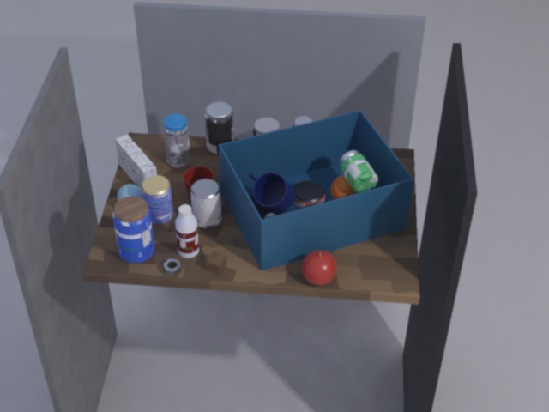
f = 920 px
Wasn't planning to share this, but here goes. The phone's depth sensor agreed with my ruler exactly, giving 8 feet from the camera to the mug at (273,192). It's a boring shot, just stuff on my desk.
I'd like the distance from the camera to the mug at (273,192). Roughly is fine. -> 8 feet
